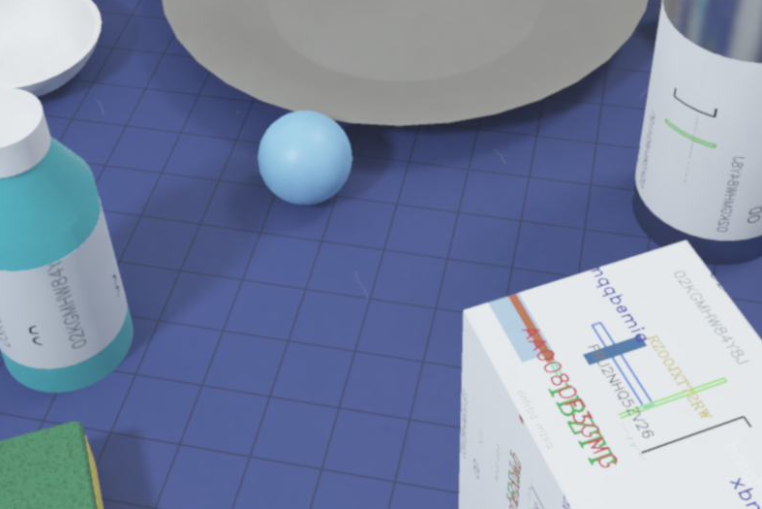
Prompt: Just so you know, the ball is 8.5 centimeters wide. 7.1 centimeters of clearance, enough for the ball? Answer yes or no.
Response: no

